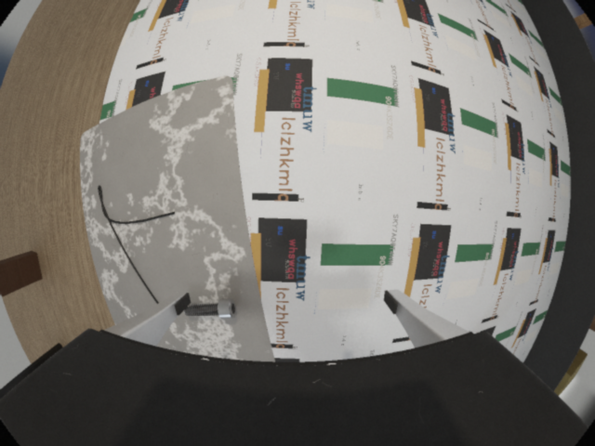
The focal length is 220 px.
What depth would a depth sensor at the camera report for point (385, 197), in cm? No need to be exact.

~24 cm.

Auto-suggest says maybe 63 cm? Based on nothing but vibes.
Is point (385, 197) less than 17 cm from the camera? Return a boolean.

False

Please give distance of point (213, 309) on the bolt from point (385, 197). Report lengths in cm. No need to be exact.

~24 cm.

